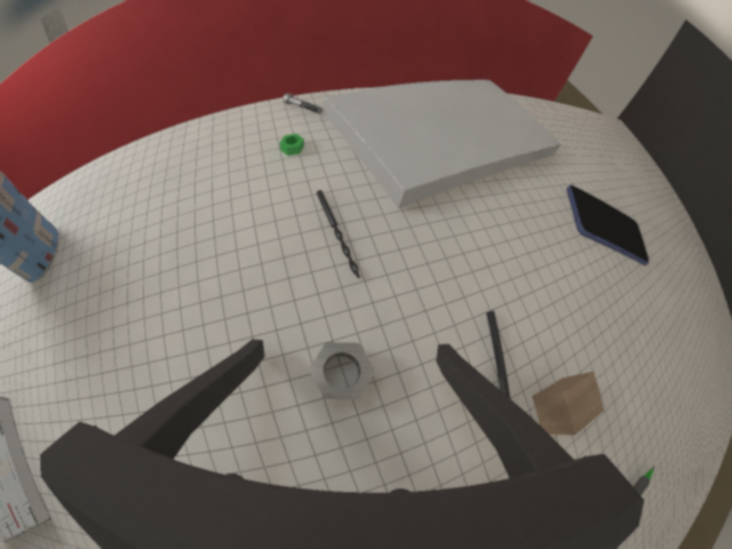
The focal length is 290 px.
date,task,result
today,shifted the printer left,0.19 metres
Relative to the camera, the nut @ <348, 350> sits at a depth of 0.156 metres.
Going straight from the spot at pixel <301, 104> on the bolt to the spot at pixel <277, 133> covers 0.045 metres.
